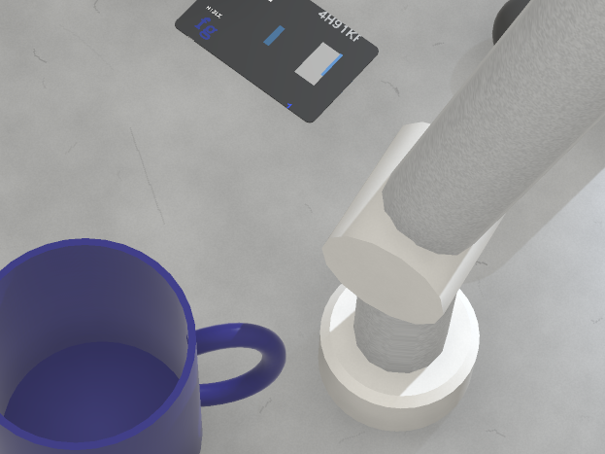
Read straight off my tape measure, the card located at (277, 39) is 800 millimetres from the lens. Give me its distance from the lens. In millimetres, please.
800
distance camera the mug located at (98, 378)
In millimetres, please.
725
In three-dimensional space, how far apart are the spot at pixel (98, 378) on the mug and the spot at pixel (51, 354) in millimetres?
21
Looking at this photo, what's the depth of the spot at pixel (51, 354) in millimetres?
729
